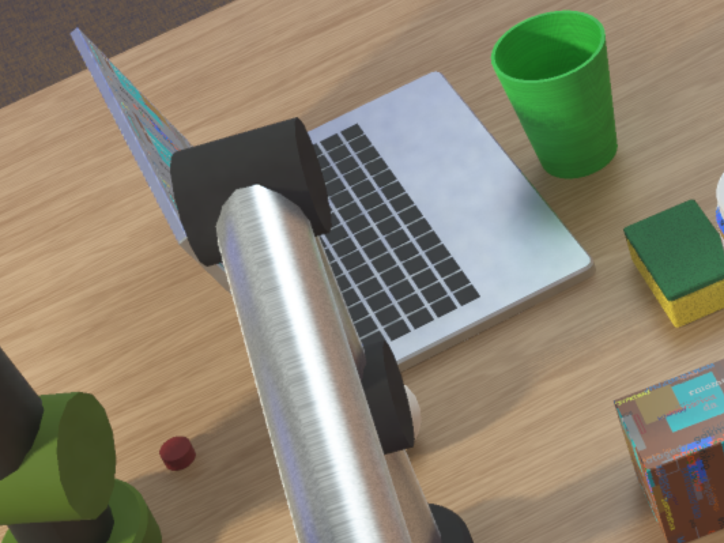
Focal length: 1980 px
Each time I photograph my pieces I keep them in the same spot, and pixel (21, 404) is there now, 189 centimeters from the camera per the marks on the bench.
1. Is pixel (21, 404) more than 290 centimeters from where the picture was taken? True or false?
False.
